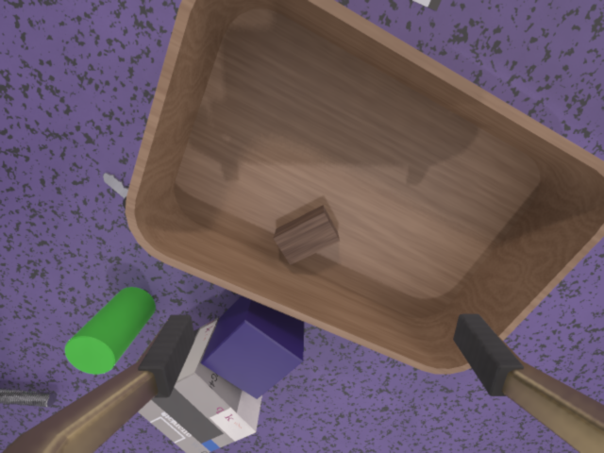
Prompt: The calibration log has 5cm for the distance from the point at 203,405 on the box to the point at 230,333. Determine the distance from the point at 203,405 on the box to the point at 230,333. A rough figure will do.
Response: 5cm

